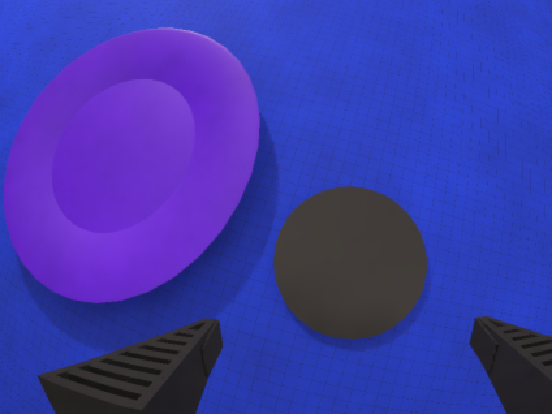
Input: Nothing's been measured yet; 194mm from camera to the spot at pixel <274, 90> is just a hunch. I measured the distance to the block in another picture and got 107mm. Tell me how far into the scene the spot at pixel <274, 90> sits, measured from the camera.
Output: About 247mm
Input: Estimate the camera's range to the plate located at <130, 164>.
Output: About 231mm
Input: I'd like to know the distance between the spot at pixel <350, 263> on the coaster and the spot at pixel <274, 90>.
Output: About 142mm
